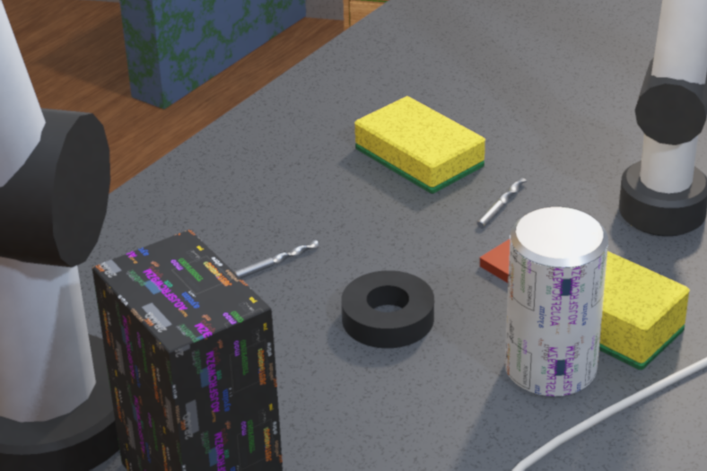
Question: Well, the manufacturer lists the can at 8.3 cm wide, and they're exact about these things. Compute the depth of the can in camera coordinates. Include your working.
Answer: Actual span ≈ 8.3 cm (from the question)
Edge pixels: (508, 298), (602, 306)
Span in pixels = sqrt((602 - 508)^2 + (306 - 298)^2) = 94 px
Focal length ≈ 1500 px
Distance from the camera = focal length * actual span / span in pixels = 1500 * 8.3 / 94 = 132.4 cm
